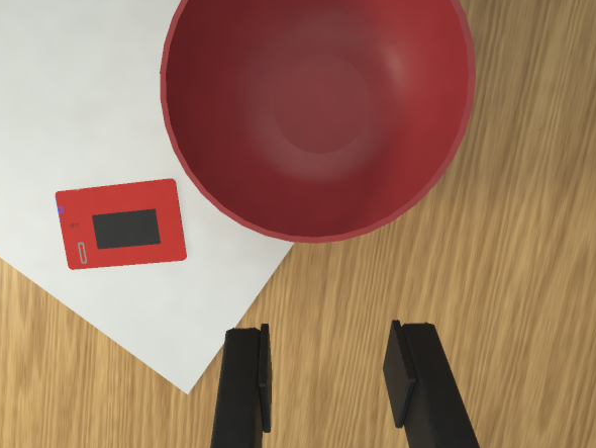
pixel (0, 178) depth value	28.4 centimetres
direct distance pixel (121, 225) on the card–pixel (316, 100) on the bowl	15 centimetres
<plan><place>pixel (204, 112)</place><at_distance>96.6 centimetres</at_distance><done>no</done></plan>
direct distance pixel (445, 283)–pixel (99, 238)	22.6 centimetres
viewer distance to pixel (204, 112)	22.6 centimetres
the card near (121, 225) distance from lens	27.5 centimetres
